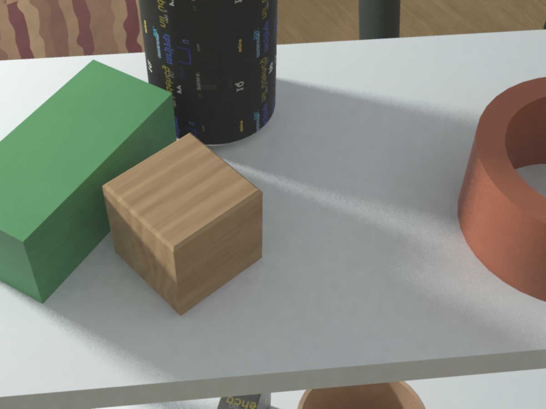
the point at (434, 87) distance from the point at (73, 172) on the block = 212 mm
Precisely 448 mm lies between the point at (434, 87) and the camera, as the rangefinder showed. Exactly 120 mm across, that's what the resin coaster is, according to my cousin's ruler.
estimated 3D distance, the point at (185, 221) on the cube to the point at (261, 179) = 81 mm
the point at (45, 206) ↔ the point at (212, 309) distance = 77 mm
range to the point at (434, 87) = 448 mm
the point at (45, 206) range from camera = 340 mm
